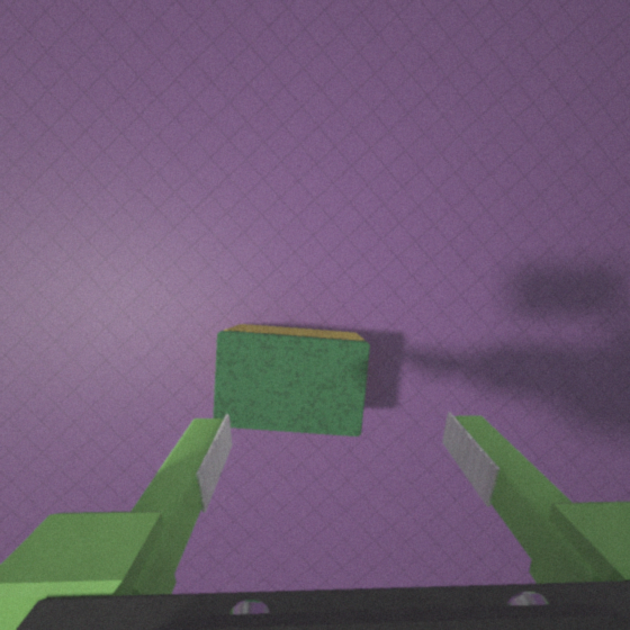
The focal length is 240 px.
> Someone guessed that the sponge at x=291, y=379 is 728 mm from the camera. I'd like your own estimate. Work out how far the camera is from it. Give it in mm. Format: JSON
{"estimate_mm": 145}
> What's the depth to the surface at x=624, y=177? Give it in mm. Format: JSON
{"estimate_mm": 177}
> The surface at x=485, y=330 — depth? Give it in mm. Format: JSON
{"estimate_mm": 185}
